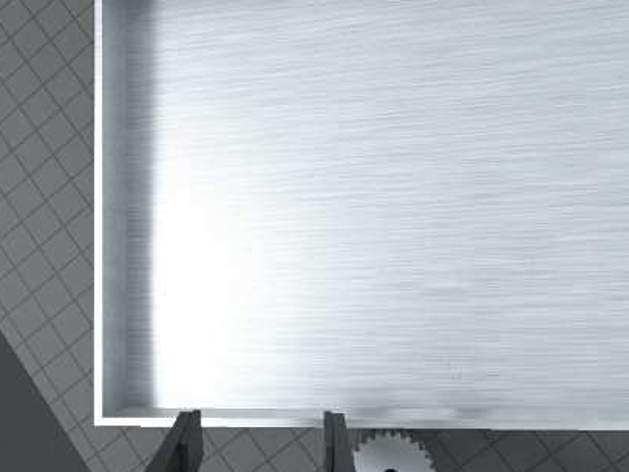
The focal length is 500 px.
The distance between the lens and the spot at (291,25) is 21.5 cm.
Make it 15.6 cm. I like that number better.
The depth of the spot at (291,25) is 21.5 cm.
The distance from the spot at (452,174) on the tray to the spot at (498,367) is 7.5 cm.
